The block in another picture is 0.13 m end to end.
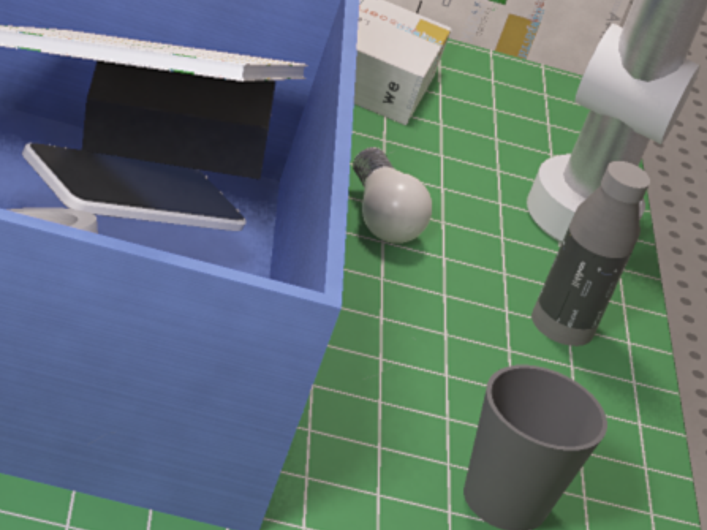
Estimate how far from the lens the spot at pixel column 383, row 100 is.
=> ~1.72 m
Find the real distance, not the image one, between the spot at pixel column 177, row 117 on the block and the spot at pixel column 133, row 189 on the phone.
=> ~0.05 m
